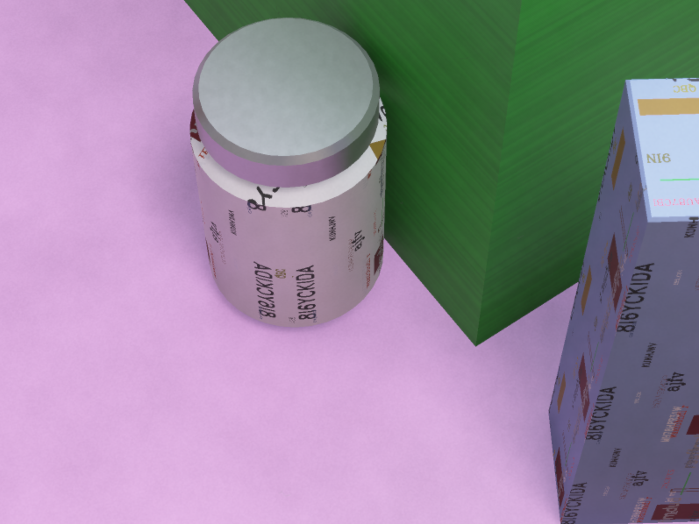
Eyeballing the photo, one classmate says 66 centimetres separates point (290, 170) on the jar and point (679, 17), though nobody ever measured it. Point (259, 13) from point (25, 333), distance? That's roughly 13.6 centimetres.
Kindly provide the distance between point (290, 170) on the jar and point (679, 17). My estimate is 11.8 centimetres.
